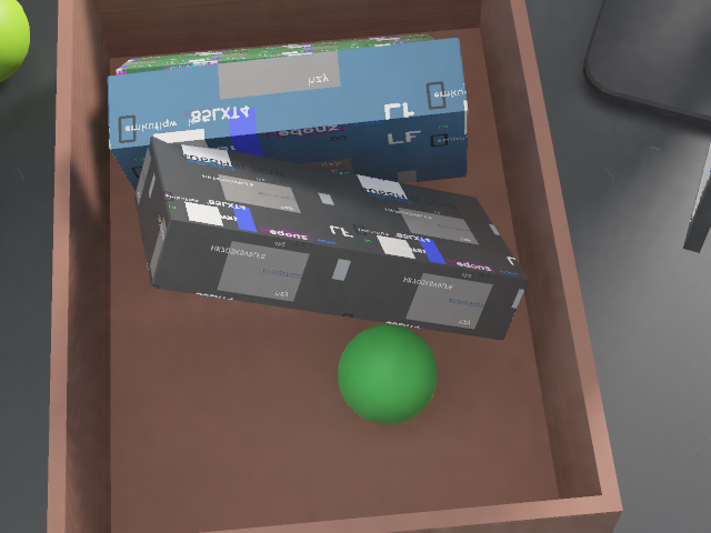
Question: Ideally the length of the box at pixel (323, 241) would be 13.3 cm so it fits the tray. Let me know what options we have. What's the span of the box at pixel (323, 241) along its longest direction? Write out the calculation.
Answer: Depth ≈ 66.4 cm
Opposite edges: (137, 208), (527, 282)
Apparent span = sqrt((527 - 137)^2 + (282 - 208)^2) = 397 px
Focal length ≈ 1340 px
Actual span = depth * apparent span / focal length = 66.4 * 397 / 1340 = 19.7 cm
